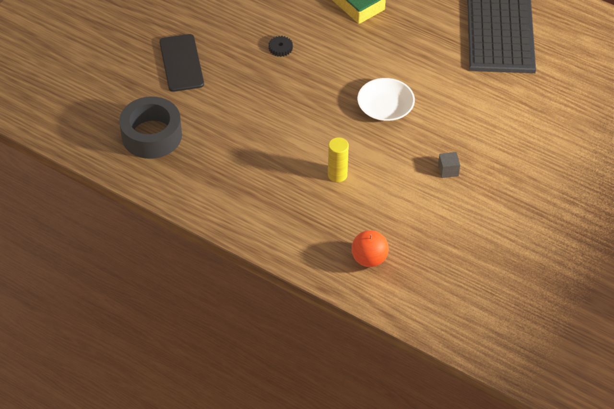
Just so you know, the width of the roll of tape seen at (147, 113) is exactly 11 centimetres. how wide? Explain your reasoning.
True span ≈ 11.0 cm (from the question)
No estimate is needed, so the answer is 11.0 cm.
